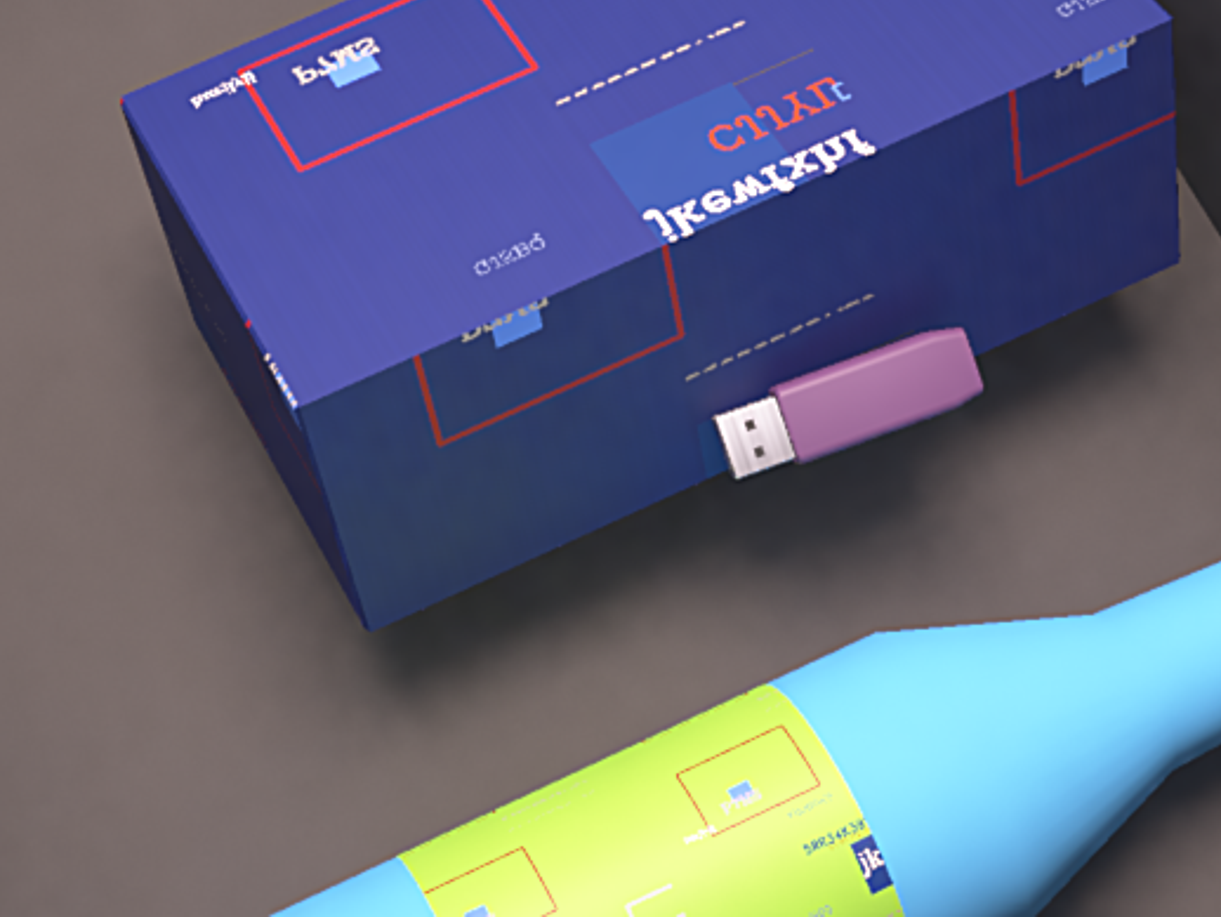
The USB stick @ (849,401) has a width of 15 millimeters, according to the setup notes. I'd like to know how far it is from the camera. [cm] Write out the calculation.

True size = 1.5 cm, as given
Endpoints: (834, 367), (861, 442)
Size in pixels = sqrt((861 - 834)**2 + (442 - 367)**2) = 80 px
Focal length ~ 3380 px
Distance = focal length * true size / size in pixels = 3380 * 1.5 / 80 = 63.4 cm
